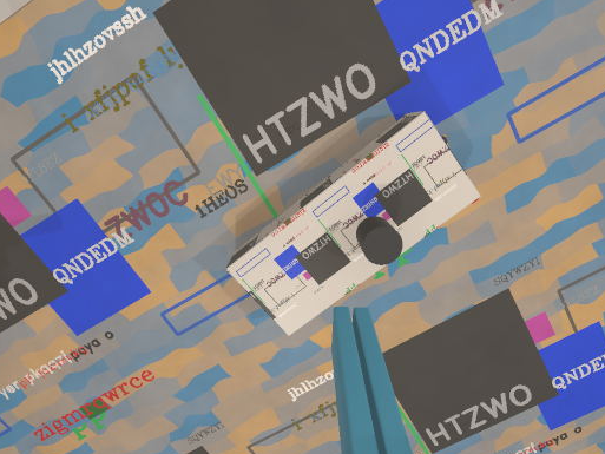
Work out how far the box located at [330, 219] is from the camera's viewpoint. 288 millimetres.
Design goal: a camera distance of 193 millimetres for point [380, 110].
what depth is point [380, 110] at 311 millimetres.
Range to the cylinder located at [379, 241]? 258 millimetres.
